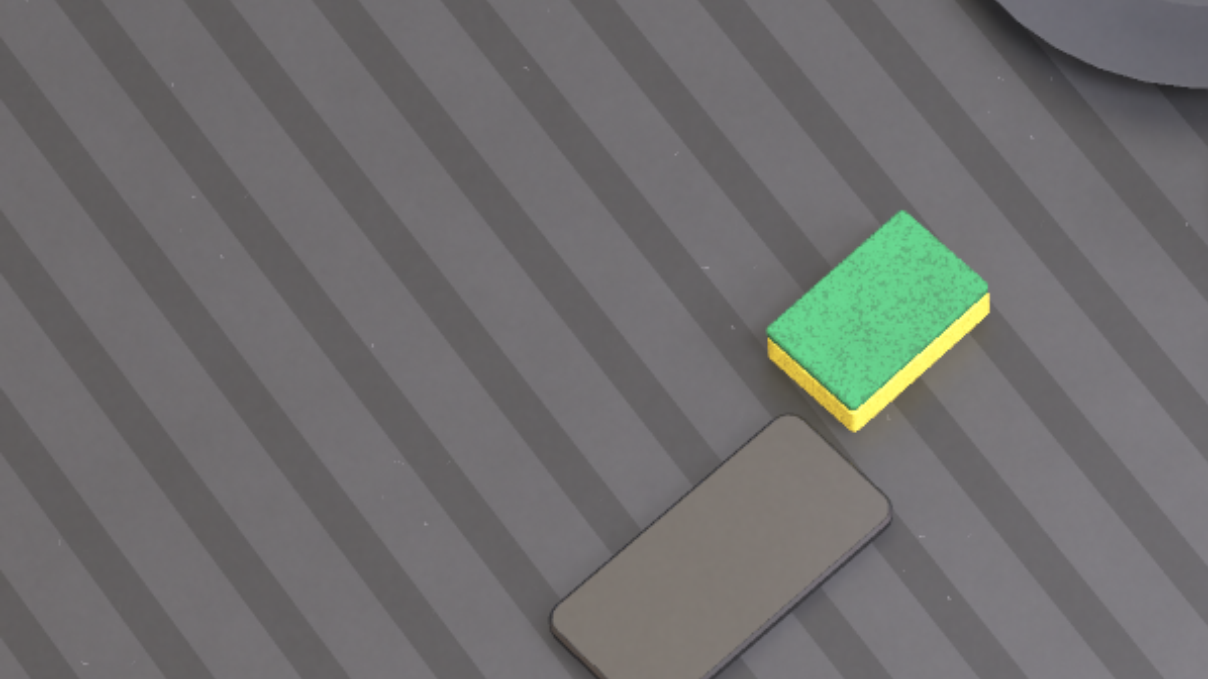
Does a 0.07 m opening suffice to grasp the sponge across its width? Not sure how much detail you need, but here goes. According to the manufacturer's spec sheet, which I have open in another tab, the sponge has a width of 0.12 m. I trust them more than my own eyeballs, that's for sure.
nope
